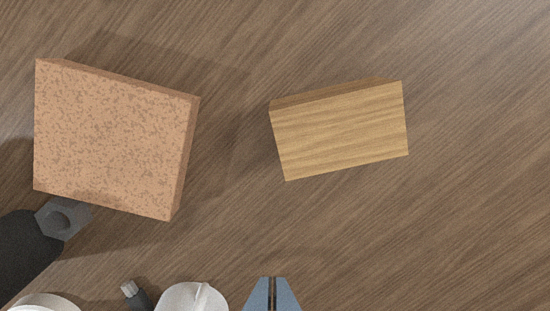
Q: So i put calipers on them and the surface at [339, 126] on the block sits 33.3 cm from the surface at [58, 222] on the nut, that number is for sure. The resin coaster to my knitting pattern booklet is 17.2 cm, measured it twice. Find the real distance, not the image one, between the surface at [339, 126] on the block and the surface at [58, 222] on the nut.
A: 33.3 cm
